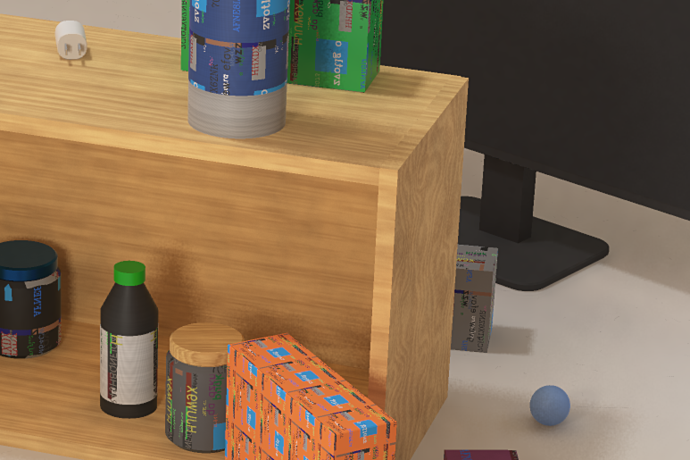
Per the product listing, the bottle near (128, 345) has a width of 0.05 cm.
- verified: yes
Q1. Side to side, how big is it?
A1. It looks closer to 0.05 meters, so I'd double-check that 0.05 cm.

